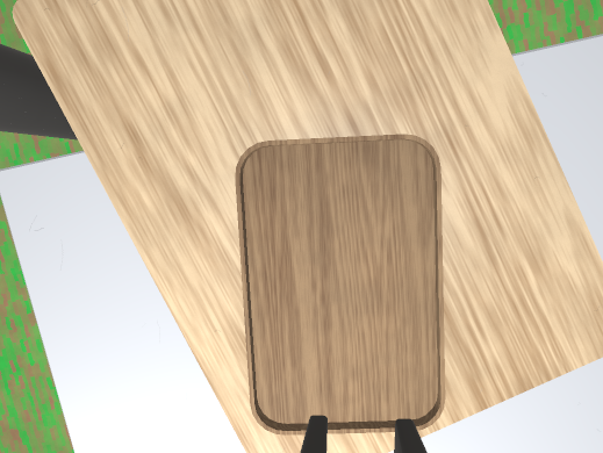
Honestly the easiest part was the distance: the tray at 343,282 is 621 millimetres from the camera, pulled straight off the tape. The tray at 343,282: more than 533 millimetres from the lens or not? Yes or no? Yes
